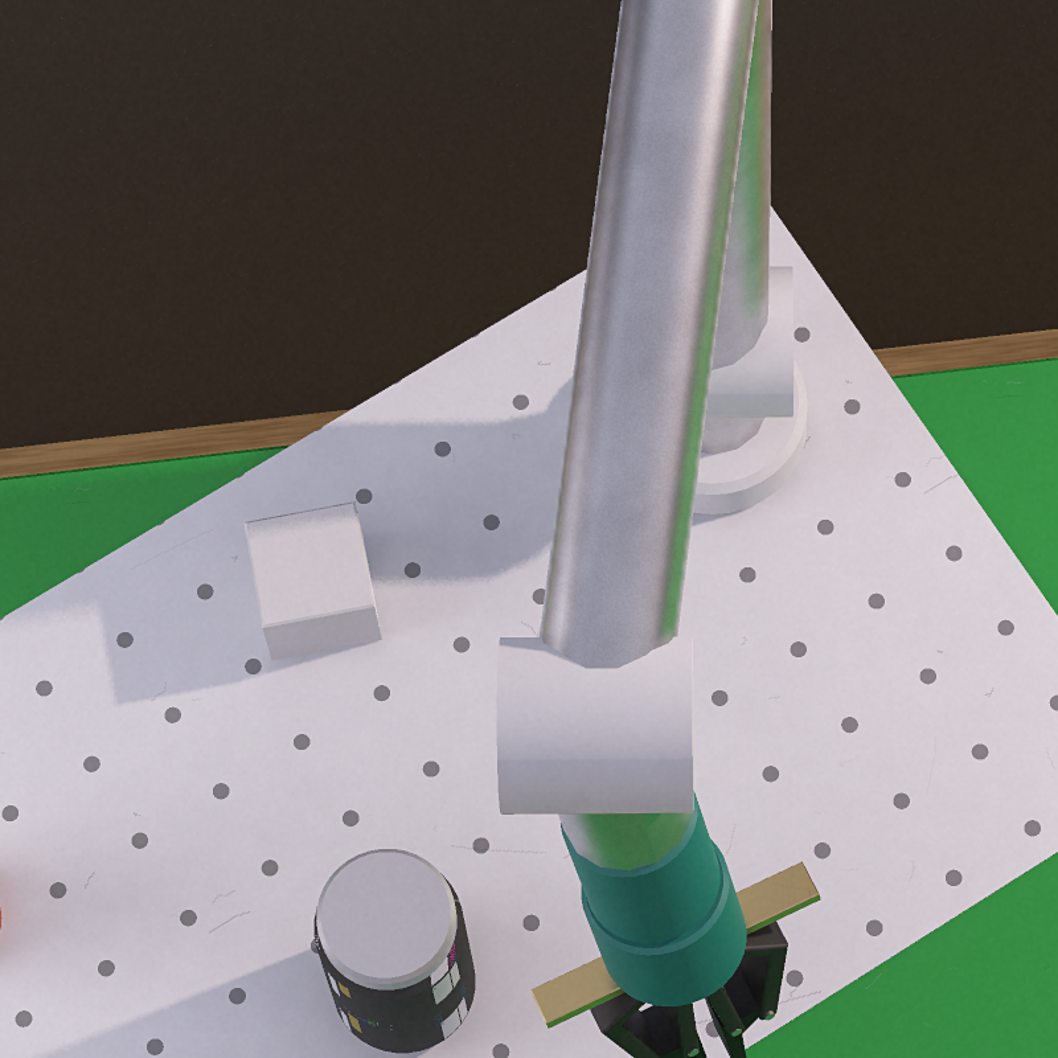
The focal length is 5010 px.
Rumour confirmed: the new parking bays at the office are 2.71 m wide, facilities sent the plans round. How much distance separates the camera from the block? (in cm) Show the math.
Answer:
Real size: about 5.0 cm
Opposite edges: (257, 591), (368, 570)
Apparent size = sqrt((368 - 257)^2 + (591 - 570)^2) = 113 px
Depth = focal length * real size / apparent size = 5010 * 5.0 / 113 = 221.7 cm
